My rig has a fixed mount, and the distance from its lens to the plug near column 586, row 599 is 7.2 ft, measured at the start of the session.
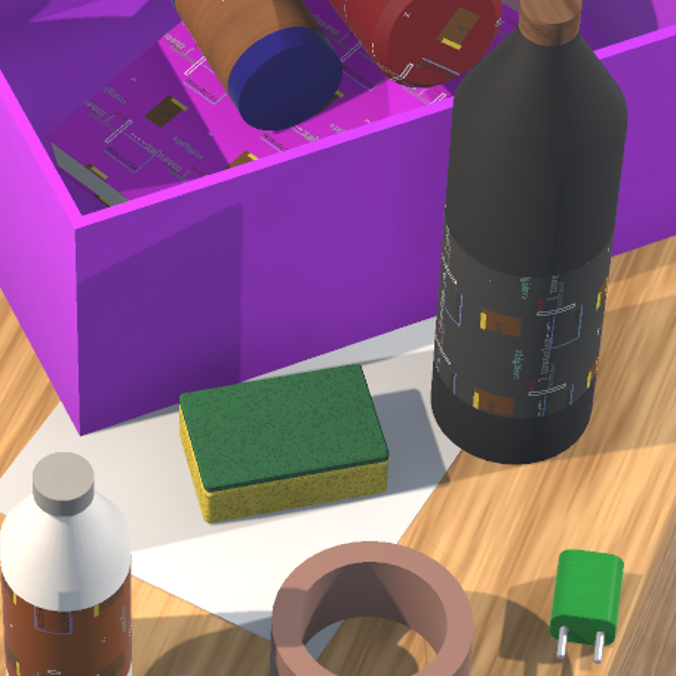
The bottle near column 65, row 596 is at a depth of 6.8 ft.
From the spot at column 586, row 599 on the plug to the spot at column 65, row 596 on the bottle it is 0.9 ft.
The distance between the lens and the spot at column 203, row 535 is 7.4 ft.
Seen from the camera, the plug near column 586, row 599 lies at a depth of 7.2 ft.
